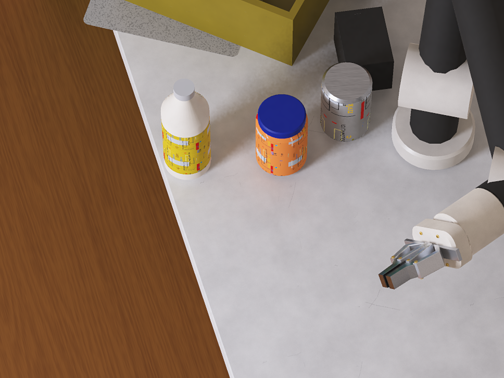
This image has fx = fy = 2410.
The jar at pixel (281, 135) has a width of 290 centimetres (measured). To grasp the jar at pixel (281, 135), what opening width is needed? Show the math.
290 centimetres can't be right, so I'll go by the picture.
Distance ≈ 347.2 cm
Opposite edges: (255, 135), (307, 135)
Apparent size = 307 - 255 = 52 px
Real size = distance * apparent size / focal length = 347.2 * 52 / 2410 = 7.5 cm
